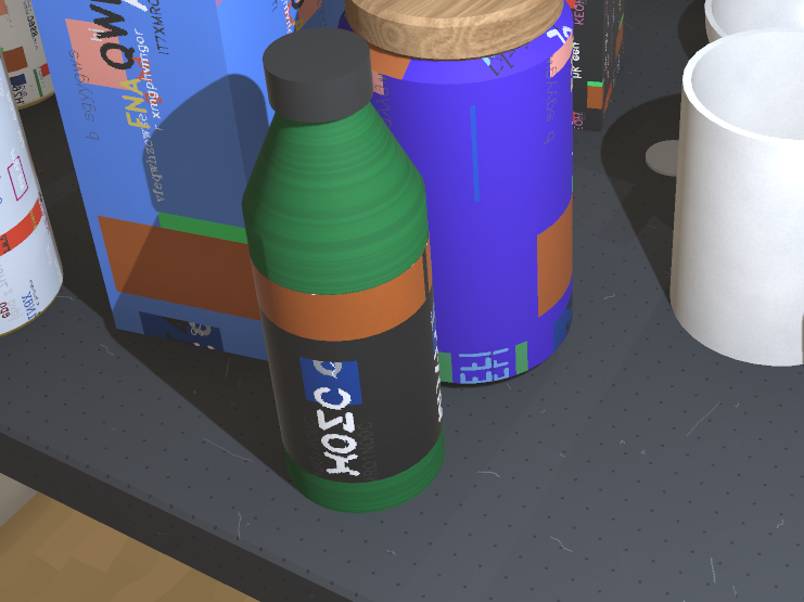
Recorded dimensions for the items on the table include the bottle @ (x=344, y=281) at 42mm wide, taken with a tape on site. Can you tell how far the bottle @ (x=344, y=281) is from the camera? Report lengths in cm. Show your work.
Actual size ≈ 4.2 cm (as stated)
Endpoints: (255, 284), (430, 255)
Size in the image = √((430 - 255)² + (284 - 255)²) = 177 px
Focal length ≈ 1430 px
Distance = focal length × actual size / size in the image = 1430 × 4.2 / 177 = 33.9 cm
